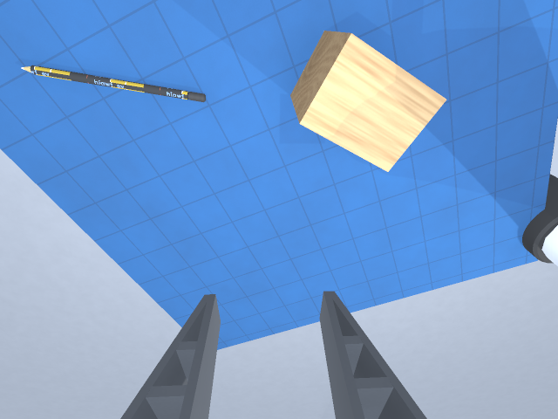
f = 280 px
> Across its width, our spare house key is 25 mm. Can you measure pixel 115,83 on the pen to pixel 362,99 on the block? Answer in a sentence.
The direct distance between pixel 115,83 on the pen and pixel 362,99 on the block works out to 202 mm.
